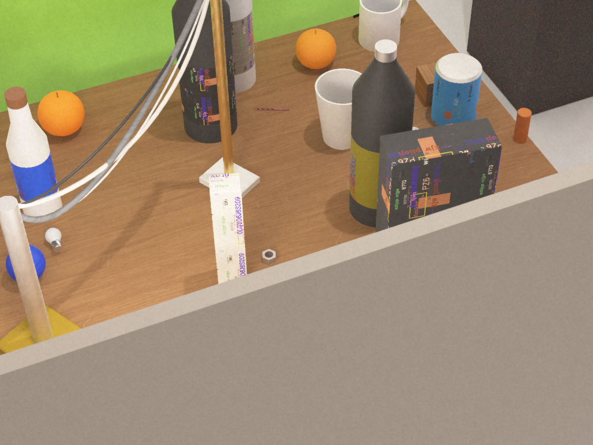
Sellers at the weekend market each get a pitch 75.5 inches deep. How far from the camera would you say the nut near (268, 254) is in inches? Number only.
69.1
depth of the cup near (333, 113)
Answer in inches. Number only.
72.7
